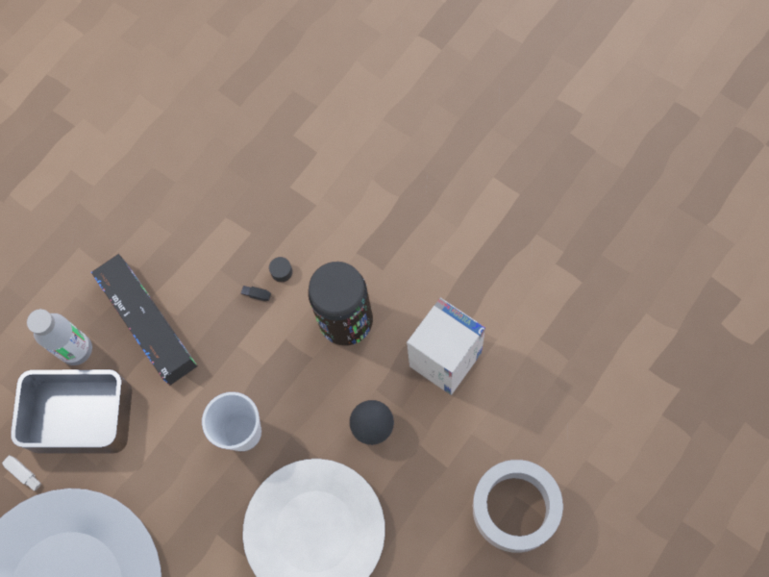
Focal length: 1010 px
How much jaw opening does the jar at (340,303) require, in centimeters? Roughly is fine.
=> About 7 cm.
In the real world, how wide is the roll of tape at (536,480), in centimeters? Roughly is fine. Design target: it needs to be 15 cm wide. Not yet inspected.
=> About 11 cm.
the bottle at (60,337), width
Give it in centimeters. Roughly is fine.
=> About 4 cm.
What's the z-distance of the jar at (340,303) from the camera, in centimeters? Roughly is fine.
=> About 121 cm.
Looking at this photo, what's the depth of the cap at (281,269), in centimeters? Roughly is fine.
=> About 135 cm.
